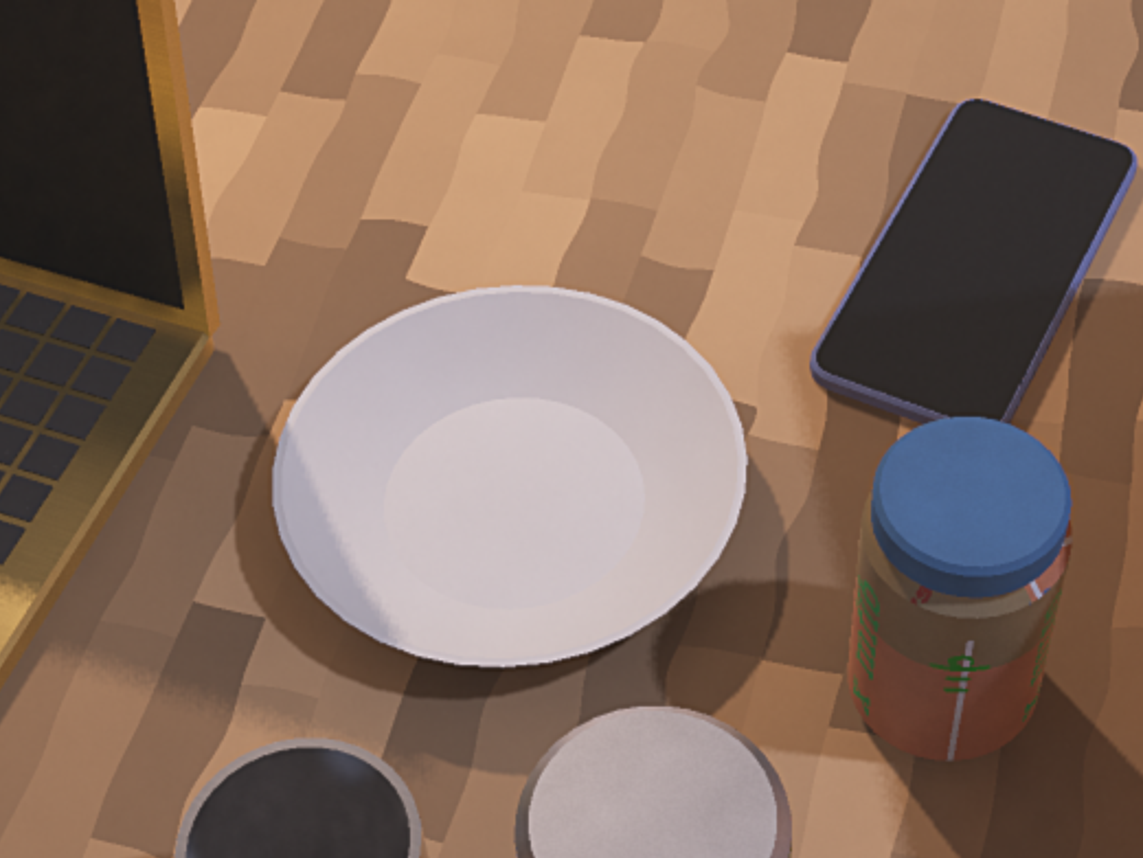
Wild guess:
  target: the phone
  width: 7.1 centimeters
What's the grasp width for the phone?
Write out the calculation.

Depth ~ 84.0 cm
Edges: (888, 222), (1065, 313)
Span in the image = sqrt((1065 - 888)**2 + (313 - 222)**2) = 199 px
Focal length ~ 2240 px
Actual span = depth * span in the image / focal length = 84.0 * 199 / 2240 = 7.5 cm
